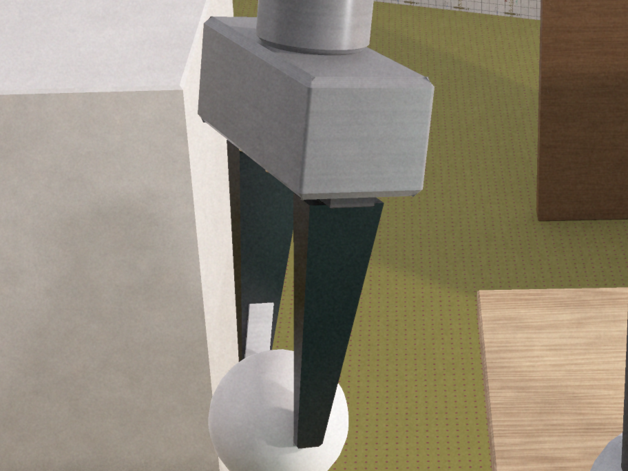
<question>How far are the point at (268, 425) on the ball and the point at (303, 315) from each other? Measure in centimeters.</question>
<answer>6.4 cm</answer>
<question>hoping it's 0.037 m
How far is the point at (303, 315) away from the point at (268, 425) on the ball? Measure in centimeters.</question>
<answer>6.4 cm</answer>
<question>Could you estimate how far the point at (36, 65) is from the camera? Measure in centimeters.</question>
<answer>174 cm</answer>
